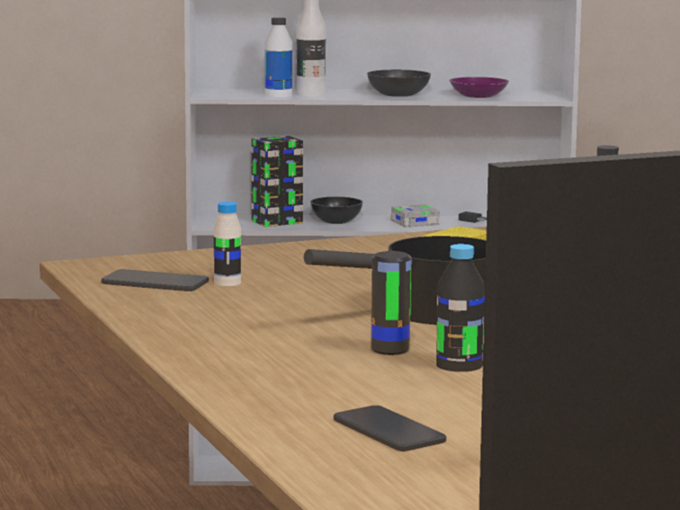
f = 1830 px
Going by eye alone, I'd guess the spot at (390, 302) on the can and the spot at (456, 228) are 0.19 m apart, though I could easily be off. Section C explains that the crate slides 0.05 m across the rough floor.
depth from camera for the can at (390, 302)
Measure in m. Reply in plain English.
Depth: 2.44 m.
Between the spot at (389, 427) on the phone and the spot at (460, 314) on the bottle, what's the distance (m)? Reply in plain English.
Estimated: 0.28 m.
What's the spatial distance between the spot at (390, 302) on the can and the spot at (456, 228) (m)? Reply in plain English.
About 0.7 m, straight-line.
